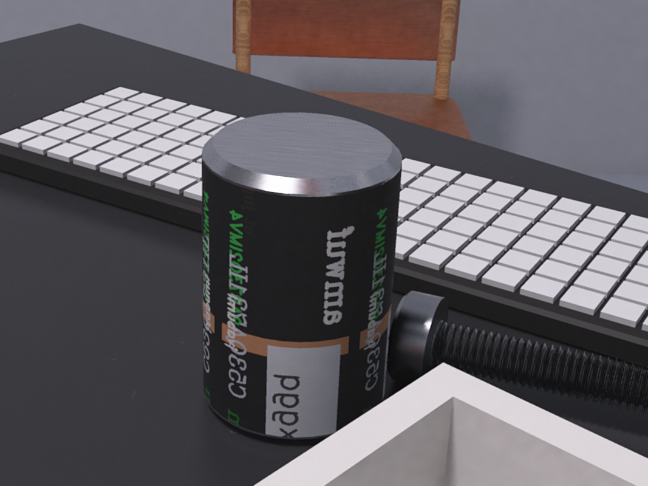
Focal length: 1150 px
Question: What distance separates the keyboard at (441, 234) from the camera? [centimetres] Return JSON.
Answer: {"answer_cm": 57}

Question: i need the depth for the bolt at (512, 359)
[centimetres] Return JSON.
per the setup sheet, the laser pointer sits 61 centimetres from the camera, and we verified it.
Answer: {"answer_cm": 46}

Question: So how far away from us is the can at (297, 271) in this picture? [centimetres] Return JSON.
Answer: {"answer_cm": 40}

